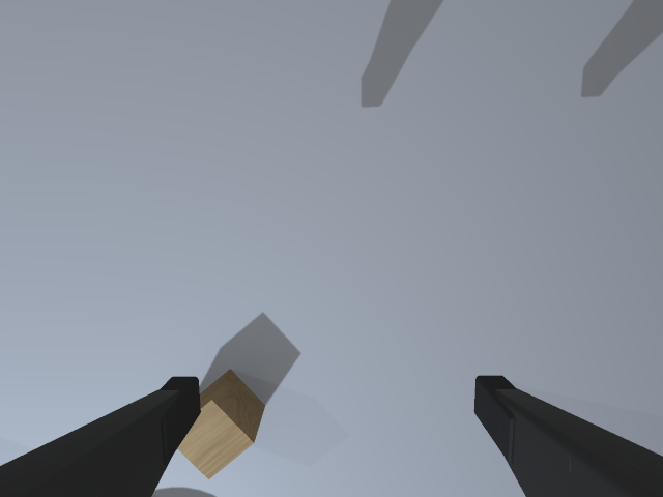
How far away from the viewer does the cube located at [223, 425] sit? 155 mm.
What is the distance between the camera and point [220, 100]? 165 mm.
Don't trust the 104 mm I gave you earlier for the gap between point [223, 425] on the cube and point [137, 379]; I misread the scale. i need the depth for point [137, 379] 183 mm.
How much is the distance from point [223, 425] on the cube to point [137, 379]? 65 mm.
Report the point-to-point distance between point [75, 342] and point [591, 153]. 299 mm.
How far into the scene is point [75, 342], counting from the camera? 179 mm.
